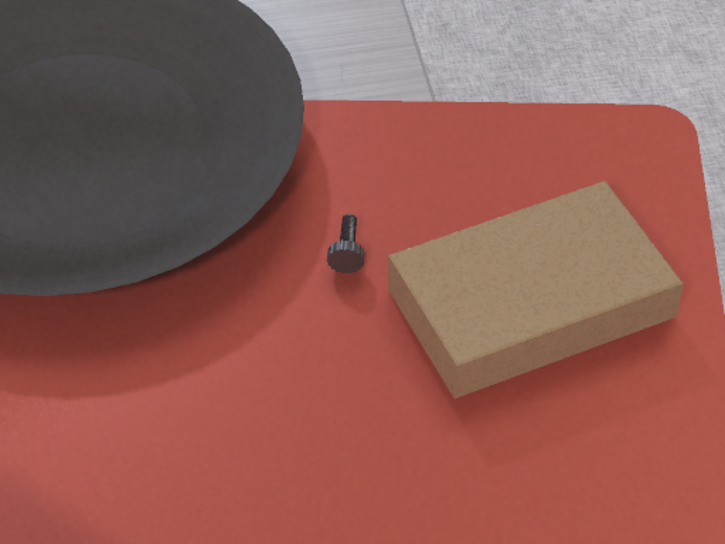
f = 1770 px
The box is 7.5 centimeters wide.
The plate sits 92.4 centimeters from the camera.
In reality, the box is 7.5 centimeters wide.
